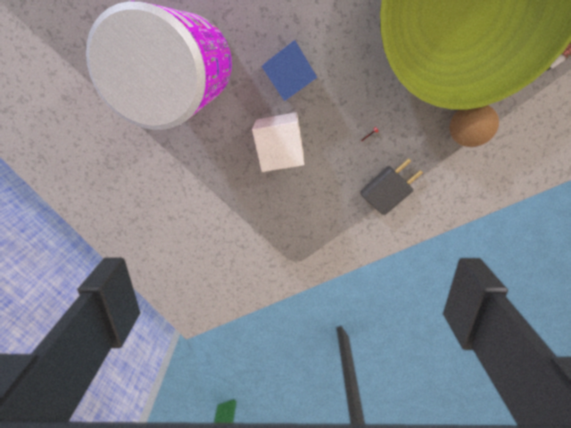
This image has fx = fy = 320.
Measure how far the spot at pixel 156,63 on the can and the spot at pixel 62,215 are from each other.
10.8 inches
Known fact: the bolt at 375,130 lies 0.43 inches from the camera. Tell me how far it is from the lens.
It looks closer to 12.6 inches, so I'd double-check that 0.43 inches.
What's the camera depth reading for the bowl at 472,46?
11.2 inches
